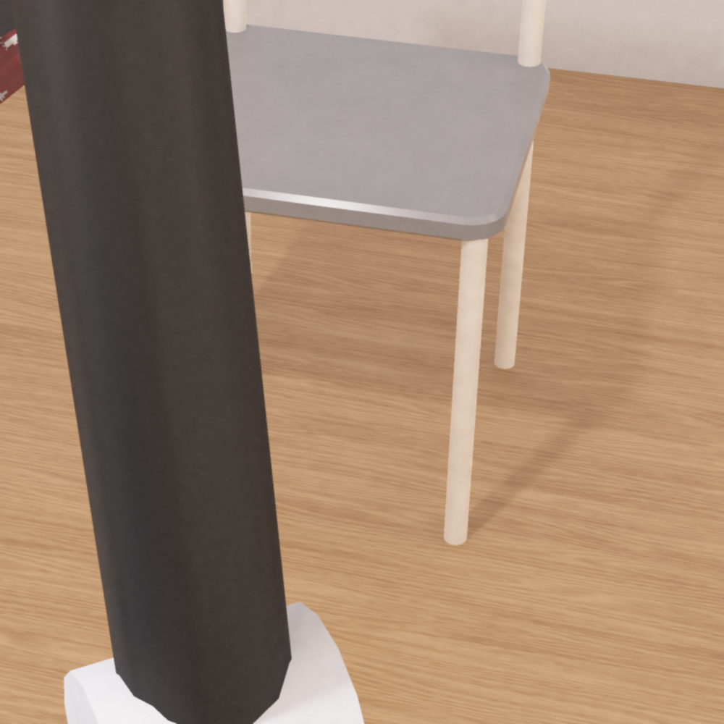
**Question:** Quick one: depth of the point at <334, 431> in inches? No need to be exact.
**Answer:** 89 inches

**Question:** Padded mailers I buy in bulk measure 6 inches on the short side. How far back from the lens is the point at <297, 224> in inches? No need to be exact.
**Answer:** 107 inches

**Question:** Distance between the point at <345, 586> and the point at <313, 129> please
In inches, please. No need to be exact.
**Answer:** 21 inches

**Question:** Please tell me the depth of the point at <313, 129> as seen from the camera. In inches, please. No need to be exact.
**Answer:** 78 inches

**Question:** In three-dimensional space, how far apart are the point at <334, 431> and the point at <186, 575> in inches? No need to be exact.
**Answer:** 63 inches

